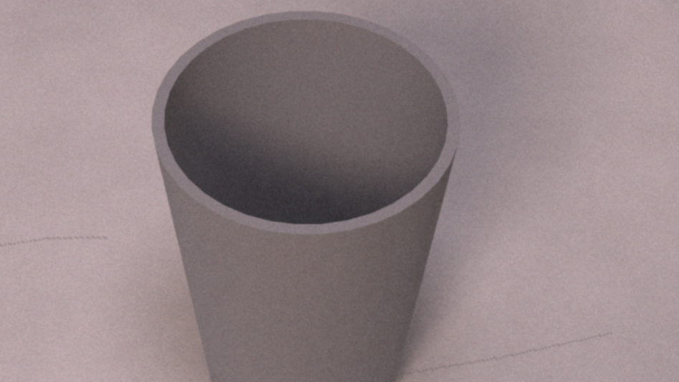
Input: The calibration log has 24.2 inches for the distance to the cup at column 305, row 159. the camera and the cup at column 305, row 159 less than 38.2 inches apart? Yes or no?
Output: Yes.
